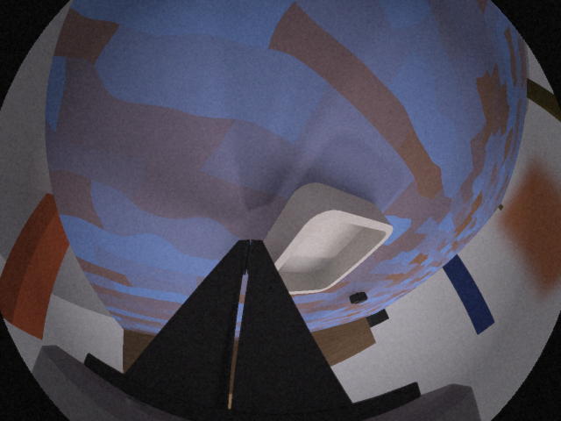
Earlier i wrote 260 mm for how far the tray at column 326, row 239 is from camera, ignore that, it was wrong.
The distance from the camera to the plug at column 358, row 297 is 280 mm.
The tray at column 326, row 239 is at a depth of 133 mm.
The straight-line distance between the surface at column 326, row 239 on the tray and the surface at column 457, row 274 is 2031 mm.
